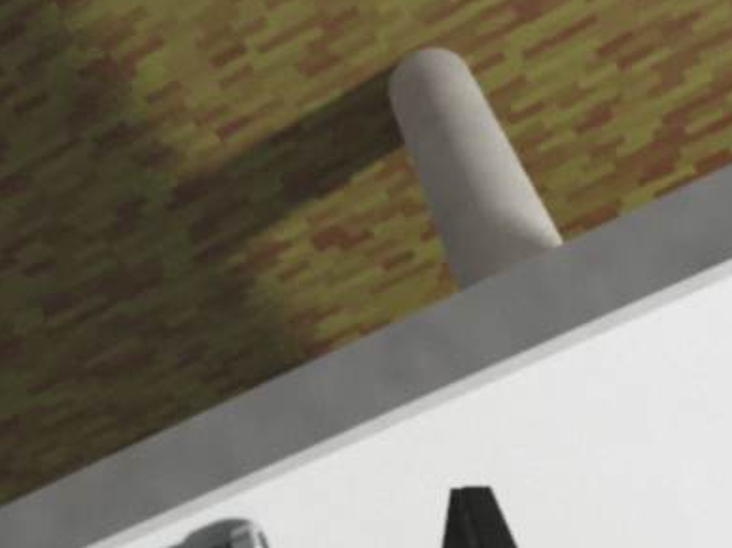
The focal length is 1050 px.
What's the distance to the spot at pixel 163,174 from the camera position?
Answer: 1174 mm.
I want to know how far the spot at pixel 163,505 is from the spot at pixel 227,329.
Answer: 1090 mm.
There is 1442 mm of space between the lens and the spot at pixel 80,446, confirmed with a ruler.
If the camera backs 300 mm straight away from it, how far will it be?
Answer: 1742 mm.
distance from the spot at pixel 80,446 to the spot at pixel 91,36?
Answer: 608 mm.
